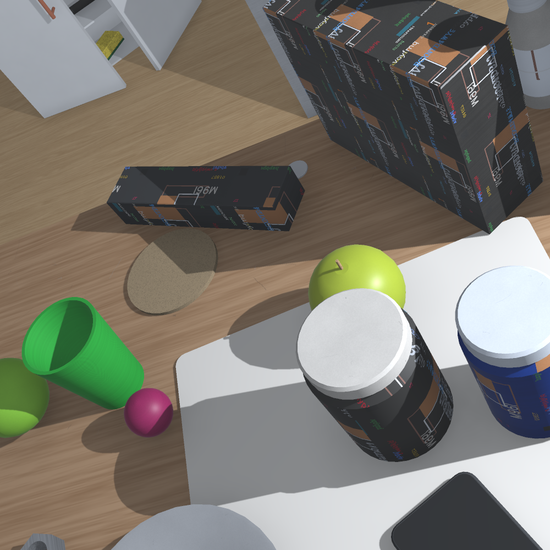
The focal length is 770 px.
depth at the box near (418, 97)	21 inches.
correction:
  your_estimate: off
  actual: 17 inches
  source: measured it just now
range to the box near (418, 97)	17 inches.
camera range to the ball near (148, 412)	20 inches.
